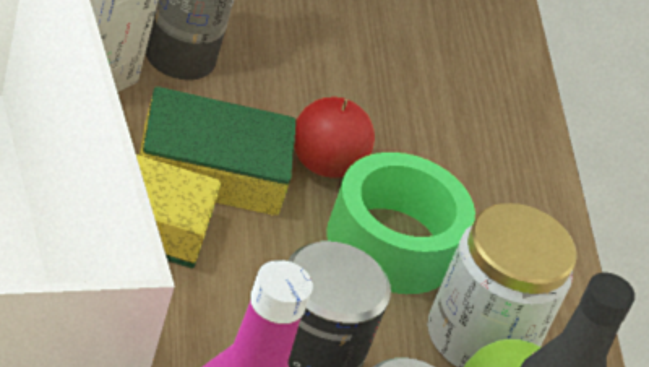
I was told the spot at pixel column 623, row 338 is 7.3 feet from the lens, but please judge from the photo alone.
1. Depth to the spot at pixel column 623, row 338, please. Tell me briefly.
Looks like 8.3 feet.
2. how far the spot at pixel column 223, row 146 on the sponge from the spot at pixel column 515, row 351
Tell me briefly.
About 0.9 feet.
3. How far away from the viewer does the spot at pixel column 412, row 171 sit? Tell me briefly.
Maybe 5.1 feet.
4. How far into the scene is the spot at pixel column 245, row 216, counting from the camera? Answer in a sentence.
It's roughly 5 feet from the lens.
